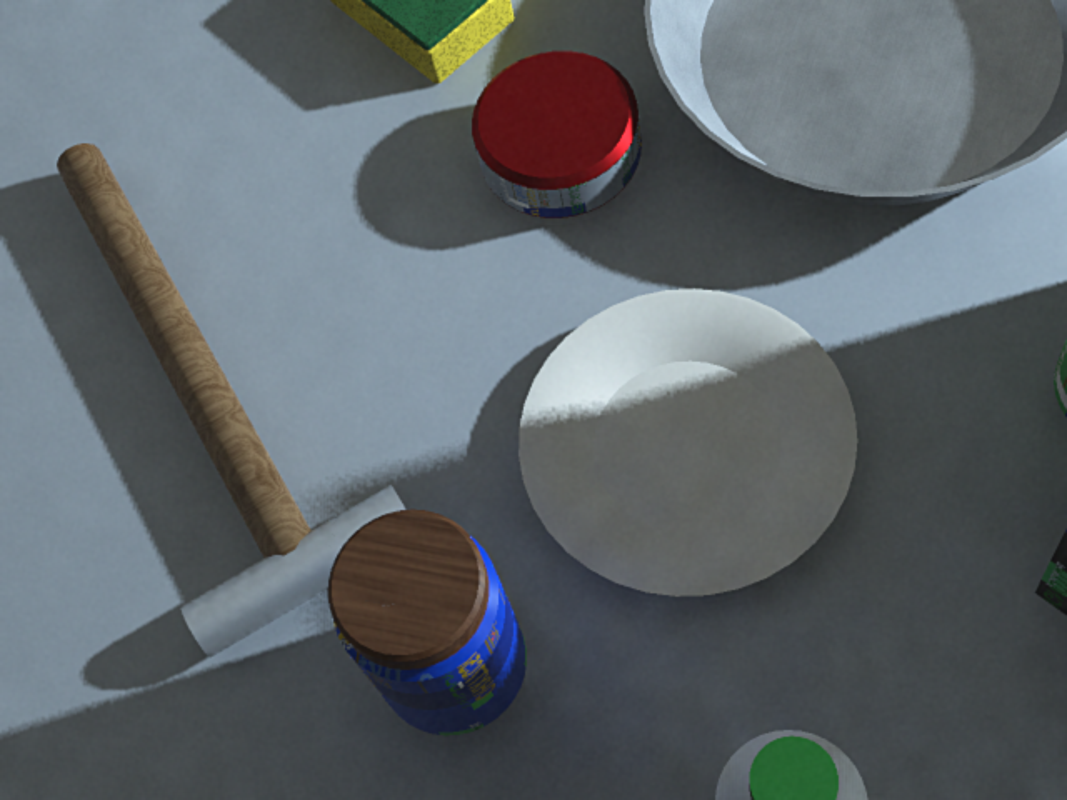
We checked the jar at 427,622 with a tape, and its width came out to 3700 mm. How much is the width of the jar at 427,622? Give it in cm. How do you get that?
3700 mm can't be right, so I'll go by the picture.
Depth ~ 61.8 cm
Opposite edges: (365, 672), (495, 570)
Size in the image = sqrt((495 - 365)**2 + (672 - 570)**2) = 165 px
Focal length ~ 1570 px
Actual size = depth * size in the image / focal length = 61.8 * 165 / 1570 = 6.5 cm
